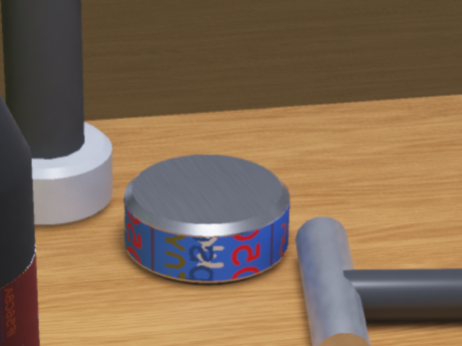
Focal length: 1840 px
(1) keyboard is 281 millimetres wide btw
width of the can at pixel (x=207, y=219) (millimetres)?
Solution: 83 millimetres.
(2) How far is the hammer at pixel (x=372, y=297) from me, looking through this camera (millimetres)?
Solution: 878 millimetres.
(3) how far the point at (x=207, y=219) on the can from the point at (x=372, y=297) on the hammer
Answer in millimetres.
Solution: 93 millimetres.
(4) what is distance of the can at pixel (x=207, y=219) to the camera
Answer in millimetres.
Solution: 910 millimetres.
